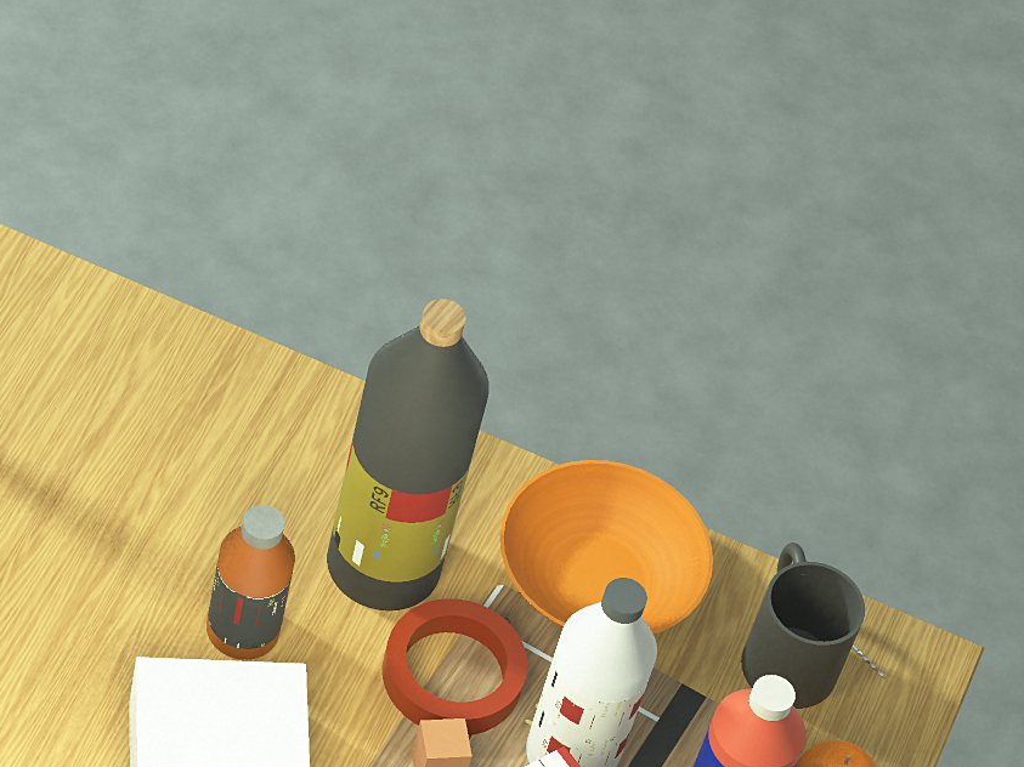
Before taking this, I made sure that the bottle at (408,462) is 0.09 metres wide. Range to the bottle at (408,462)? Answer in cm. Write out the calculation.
Physical size ≈ 9.0 cm (your figure)
Edges: (352, 439), (468, 468)
Size in pixels = sqrt((468 - 352)^2 + (468 - 439)^2) = 120 px
Focal length ≈ 3830 px
Depth = focal length * physical size / size in pixels = 3830 * 9.0 / 120 = 287.2 cm
